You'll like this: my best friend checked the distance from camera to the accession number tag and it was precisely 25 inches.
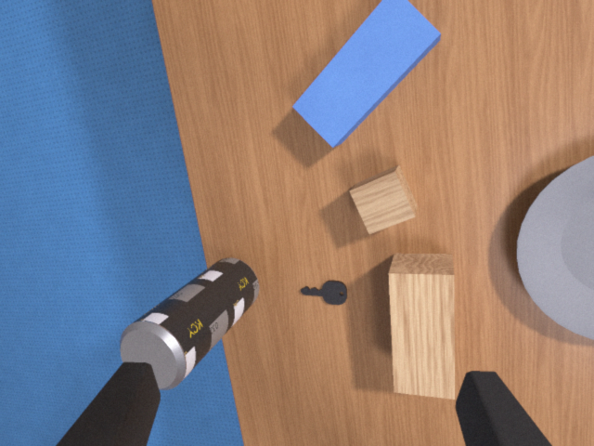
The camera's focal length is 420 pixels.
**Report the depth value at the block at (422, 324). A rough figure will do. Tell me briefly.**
Close to 12 inches.

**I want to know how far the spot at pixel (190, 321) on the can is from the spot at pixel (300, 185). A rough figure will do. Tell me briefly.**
approx 6 inches

